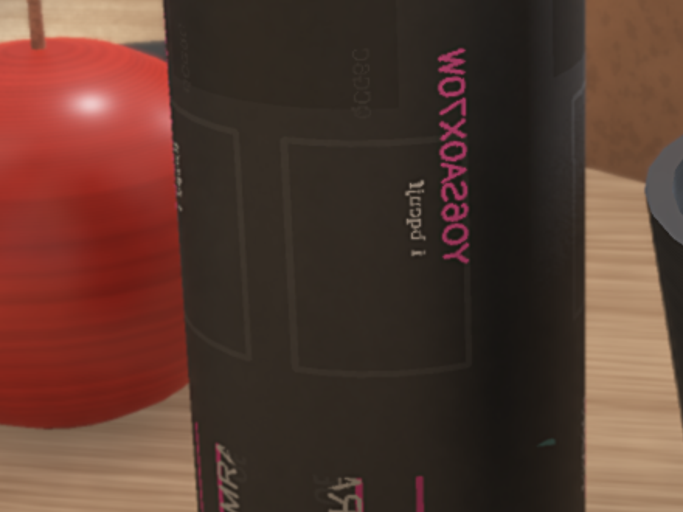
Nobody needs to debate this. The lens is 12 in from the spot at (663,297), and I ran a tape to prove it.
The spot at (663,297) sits 12 in from the camera.
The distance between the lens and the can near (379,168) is 13 in.
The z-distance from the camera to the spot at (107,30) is 33 in.
